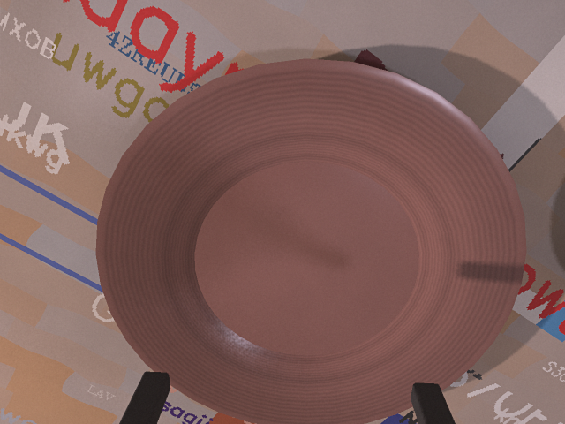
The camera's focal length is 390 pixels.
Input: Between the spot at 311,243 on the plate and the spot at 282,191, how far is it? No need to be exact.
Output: 3 cm
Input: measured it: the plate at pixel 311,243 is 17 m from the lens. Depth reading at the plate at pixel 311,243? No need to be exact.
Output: 17 m can't be right. It looks like about 17 cm.
